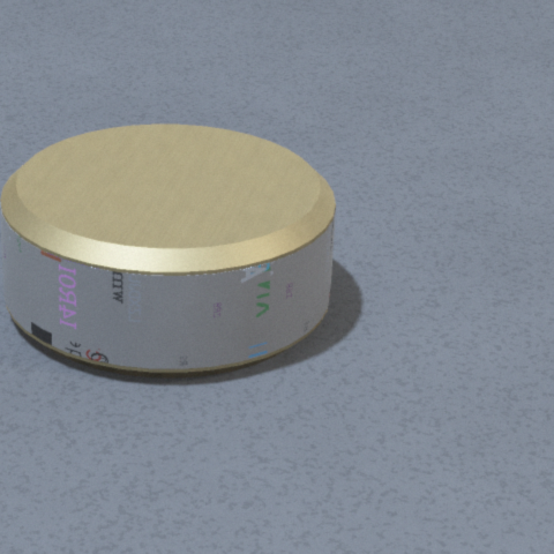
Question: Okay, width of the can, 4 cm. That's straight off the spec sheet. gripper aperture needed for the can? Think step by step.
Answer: Real size = 4.0 cm (from the question)
Answer: 4.0 cm
